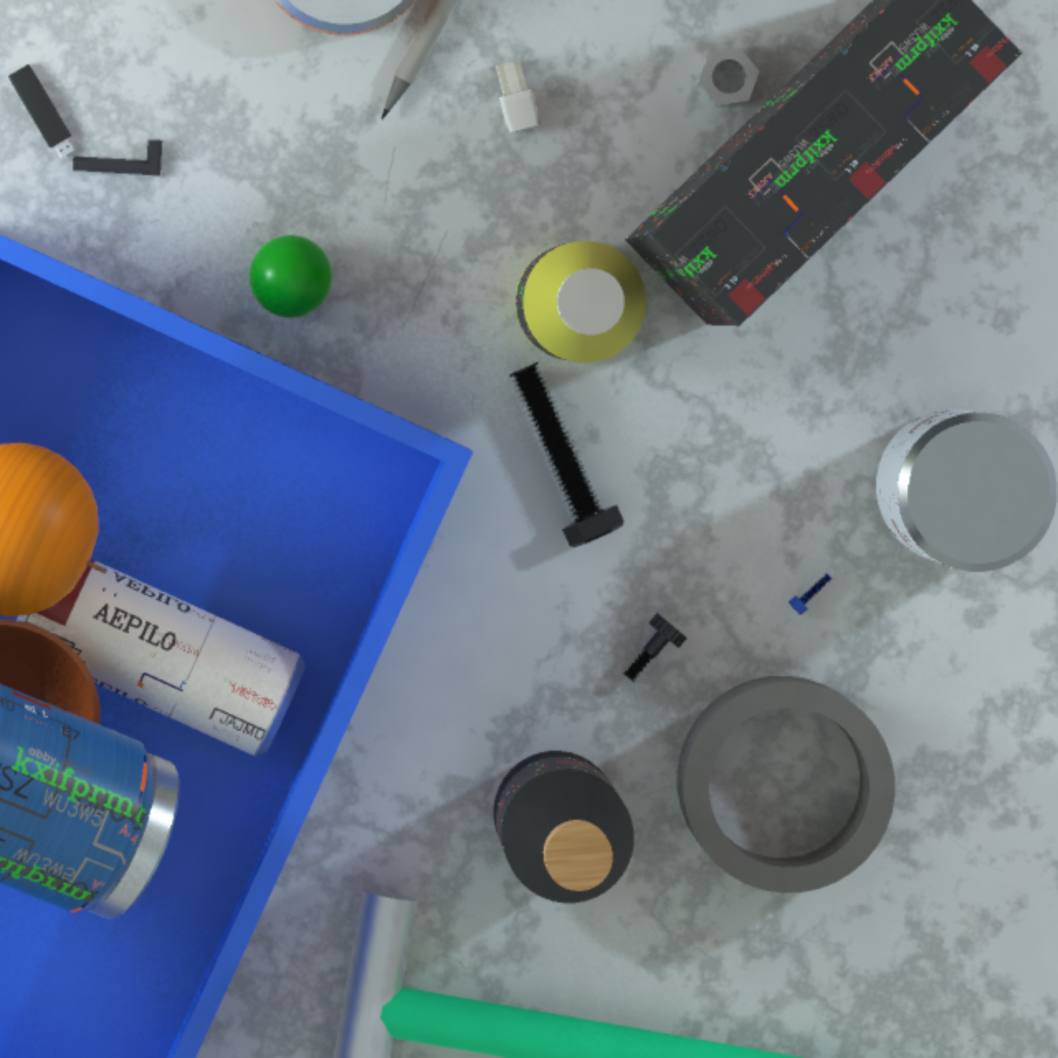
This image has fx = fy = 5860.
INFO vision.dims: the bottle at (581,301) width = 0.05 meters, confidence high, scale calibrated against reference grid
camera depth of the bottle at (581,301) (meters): 2.18
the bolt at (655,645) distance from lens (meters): 2.32
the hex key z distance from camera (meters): 2.31
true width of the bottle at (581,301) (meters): 0.05
